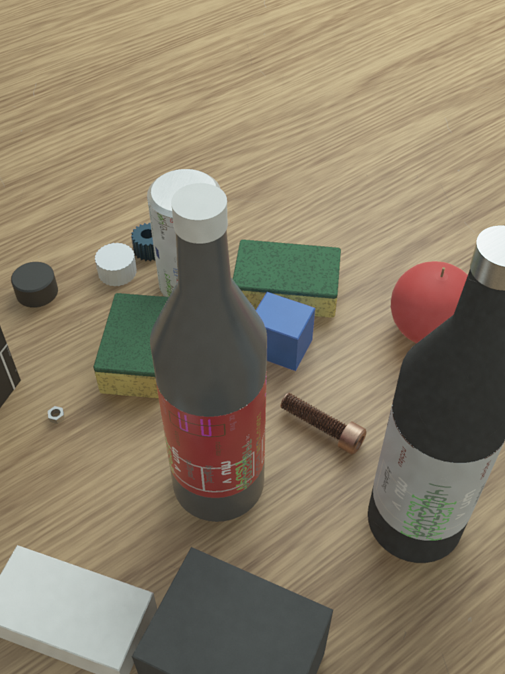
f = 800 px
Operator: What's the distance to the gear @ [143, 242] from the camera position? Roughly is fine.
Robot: I'd estimate 81 cm.
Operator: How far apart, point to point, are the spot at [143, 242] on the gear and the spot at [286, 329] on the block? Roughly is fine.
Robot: The distance is about 20 cm.
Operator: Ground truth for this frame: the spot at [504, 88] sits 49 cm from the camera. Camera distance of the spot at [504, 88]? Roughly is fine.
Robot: Depth: 49 cm.
